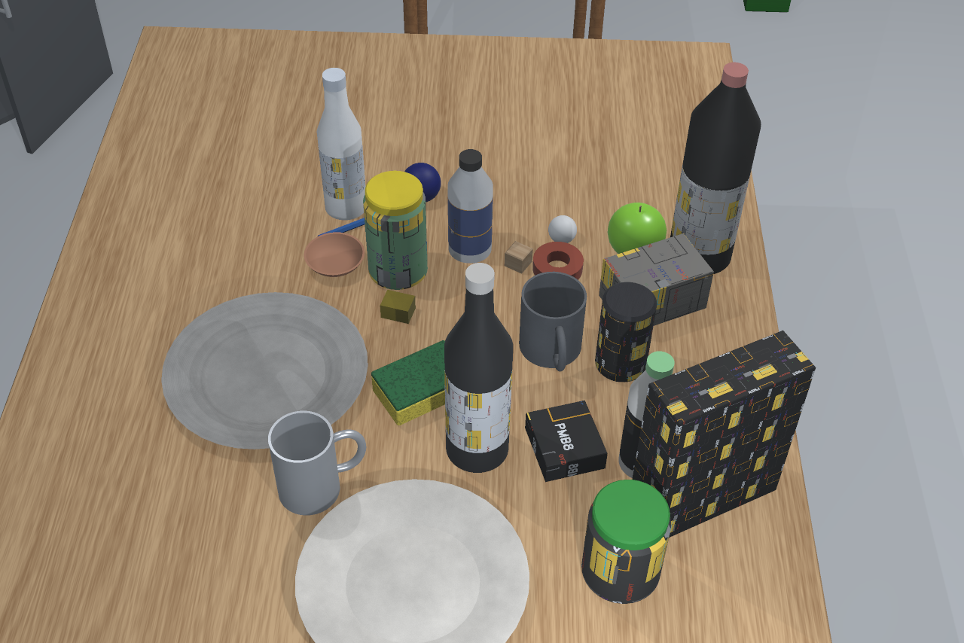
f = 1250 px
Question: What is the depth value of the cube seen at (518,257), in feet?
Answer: ~5.6 ft

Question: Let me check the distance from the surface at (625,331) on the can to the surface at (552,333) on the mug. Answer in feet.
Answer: ~0.3 ft

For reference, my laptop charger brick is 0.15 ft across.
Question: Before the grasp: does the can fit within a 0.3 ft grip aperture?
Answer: yes

